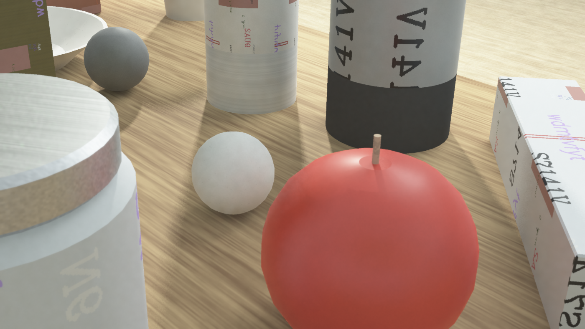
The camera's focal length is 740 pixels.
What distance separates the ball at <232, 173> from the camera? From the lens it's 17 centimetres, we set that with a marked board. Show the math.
Distance ~ 17.0 cm (given)
No estimate is needed, so the answer is 17.0 cm.
